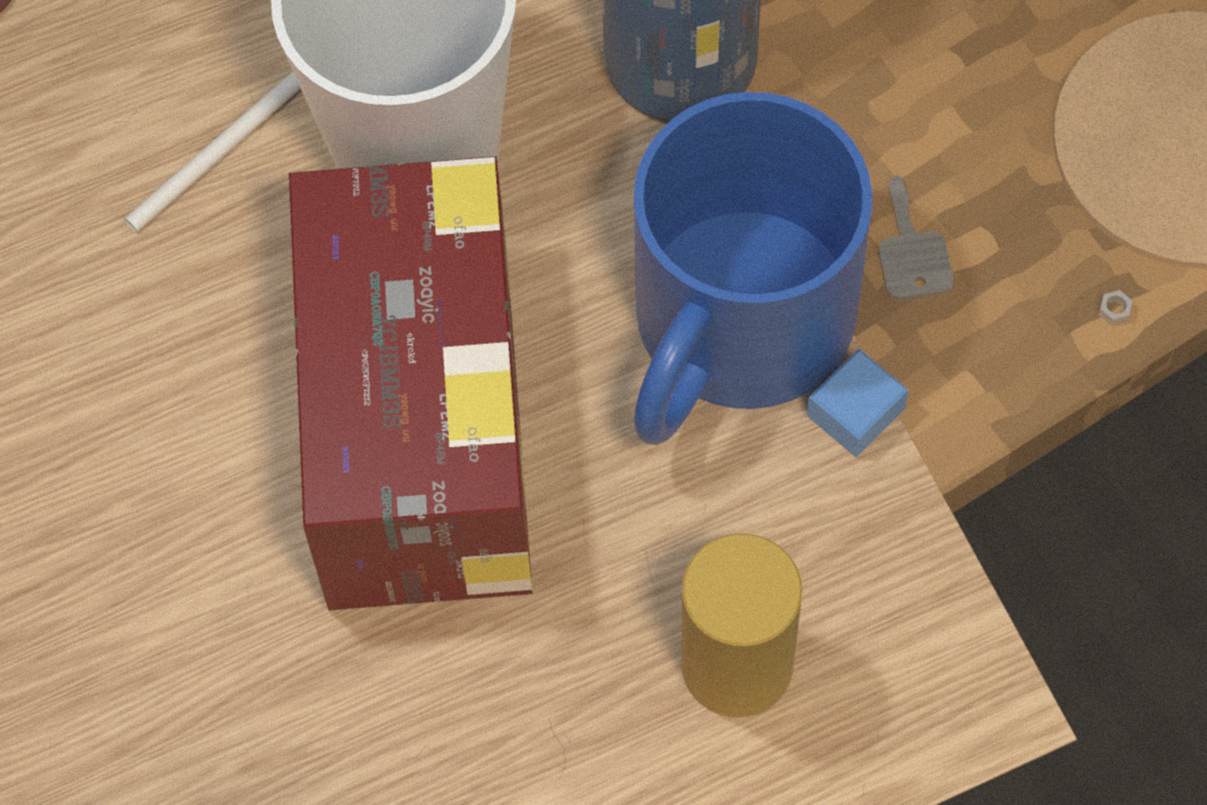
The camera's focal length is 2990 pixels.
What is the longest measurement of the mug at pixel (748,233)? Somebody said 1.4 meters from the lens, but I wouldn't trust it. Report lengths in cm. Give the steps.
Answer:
Depth ≈ 95.6 cm
Endpoints: (752, 92), (752, 408)
Size in pixels = 408 − 92 = 316 px
Real size = depth × size in pixels ÷ focal length = 95.6 × 316 ÷ 2990 = 10.1 cm
